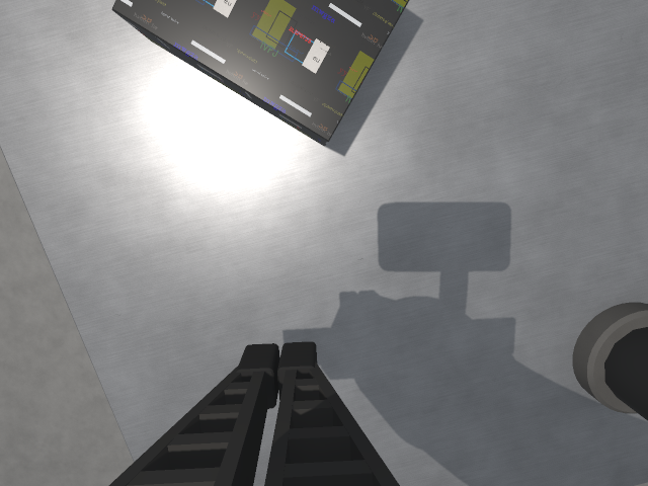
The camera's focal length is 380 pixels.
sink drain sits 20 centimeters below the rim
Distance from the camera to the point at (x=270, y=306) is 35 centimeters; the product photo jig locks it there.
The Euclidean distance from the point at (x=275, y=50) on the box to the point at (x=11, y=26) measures 22 centimeters.
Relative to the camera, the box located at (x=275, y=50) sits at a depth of 25 centimeters.
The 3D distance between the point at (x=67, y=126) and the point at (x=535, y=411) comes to 50 centimeters.
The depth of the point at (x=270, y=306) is 35 centimeters.
